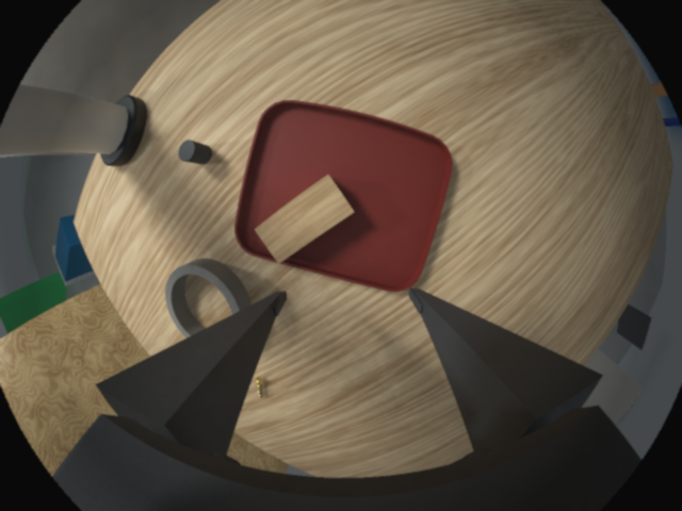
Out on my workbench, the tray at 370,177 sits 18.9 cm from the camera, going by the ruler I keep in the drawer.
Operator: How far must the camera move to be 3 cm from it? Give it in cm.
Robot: 15.9 cm
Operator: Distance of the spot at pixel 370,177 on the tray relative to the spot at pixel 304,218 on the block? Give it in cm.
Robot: Approx. 6.9 cm
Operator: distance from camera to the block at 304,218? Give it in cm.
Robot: Approx. 17.7 cm
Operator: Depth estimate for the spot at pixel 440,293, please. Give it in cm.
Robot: Approx. 21.7 cm
